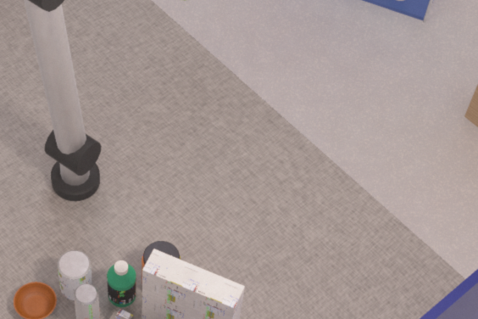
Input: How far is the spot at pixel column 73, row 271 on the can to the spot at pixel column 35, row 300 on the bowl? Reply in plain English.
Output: 0.14 metres
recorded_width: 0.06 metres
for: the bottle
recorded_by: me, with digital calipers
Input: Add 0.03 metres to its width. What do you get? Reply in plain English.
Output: It works out to 0.09 metres.
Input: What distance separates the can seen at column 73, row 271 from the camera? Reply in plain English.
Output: The camera is 2.45 metres from the can seen at column 73, row 271.
